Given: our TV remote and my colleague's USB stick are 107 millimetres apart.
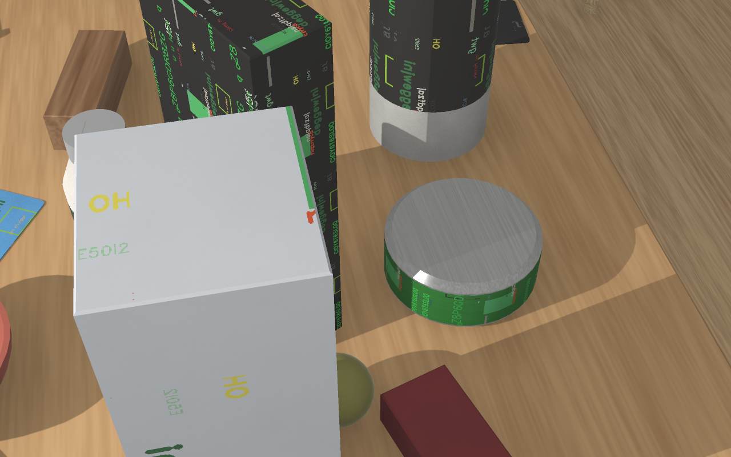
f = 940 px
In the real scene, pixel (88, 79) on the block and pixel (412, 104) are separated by 210 millimetres, point to point.
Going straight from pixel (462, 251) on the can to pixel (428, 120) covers 108 millimetres.
